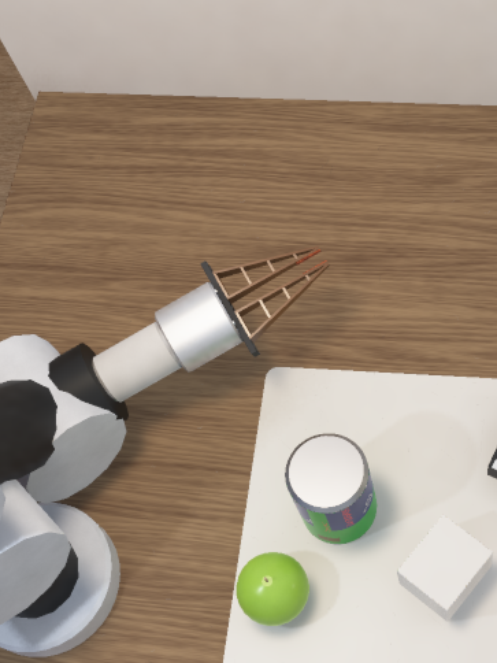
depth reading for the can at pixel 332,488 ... 86.7 centimeters
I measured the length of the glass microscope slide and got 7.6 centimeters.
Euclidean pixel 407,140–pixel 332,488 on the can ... 47.1 centimeters
